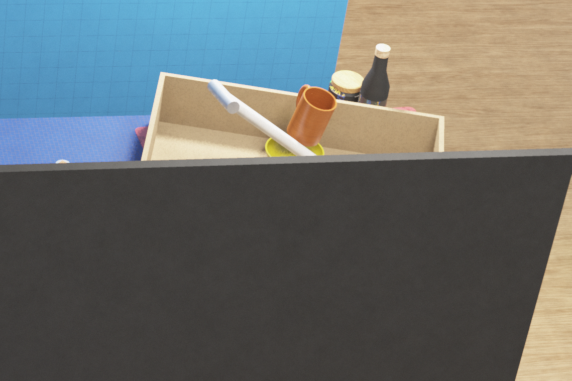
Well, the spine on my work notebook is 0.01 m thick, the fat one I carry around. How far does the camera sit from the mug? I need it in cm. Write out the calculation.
Real span ≈ 11.9 cm
Opposite edges: (297, 141), (322, 88)
Span in pixels = sqrt((322 - 297)^2 + (141 - 88)^2) = 59 px
Focal length ≈ 2040 px
Depth = focal length * real span / span in pixels = 2040 * 11.9 / 59 = 411.5 cm
